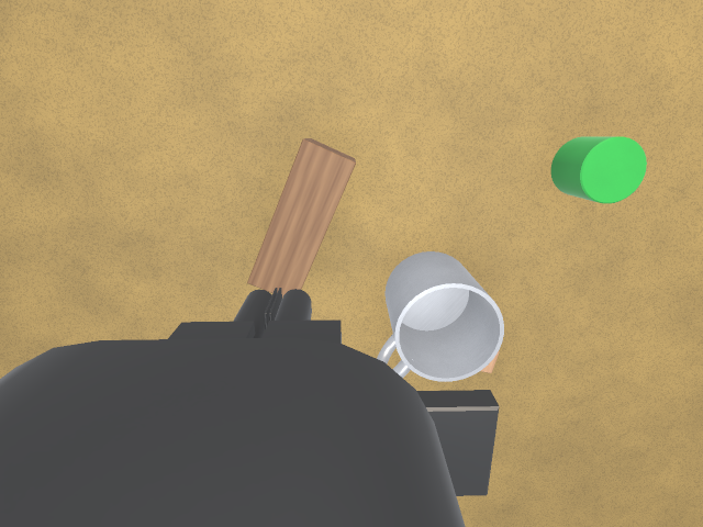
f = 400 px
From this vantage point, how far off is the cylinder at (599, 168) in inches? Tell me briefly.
Measured from the camera, the cylinder at (599, 168) is 11 inches away.

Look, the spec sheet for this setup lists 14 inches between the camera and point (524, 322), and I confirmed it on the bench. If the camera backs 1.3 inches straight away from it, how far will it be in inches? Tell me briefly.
Going by the figure you gave, it's 15.3 inches.

